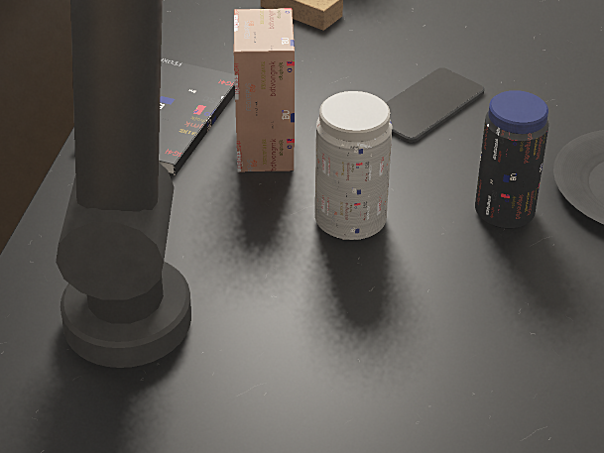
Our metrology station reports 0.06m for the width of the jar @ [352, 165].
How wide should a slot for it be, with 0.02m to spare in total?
0.08m
